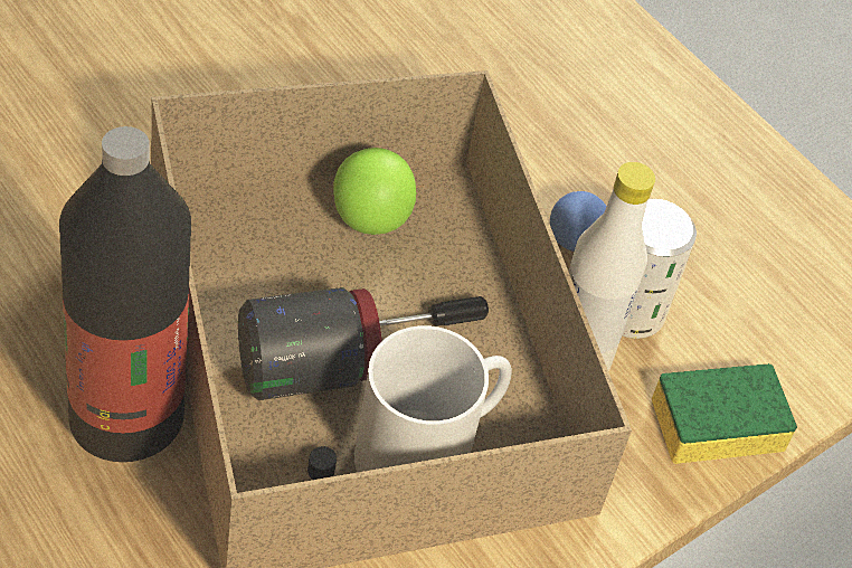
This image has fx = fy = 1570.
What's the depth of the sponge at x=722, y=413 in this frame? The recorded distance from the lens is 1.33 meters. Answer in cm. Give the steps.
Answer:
Depth ≈ 133.0 cm (given)
So the depth is 133.0 cm.
